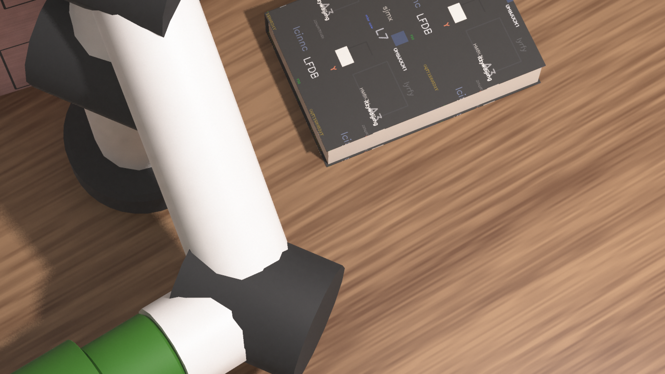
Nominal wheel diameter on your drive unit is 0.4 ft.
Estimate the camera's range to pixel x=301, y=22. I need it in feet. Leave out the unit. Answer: 4.4
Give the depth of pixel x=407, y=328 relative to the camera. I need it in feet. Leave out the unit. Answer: 4.2
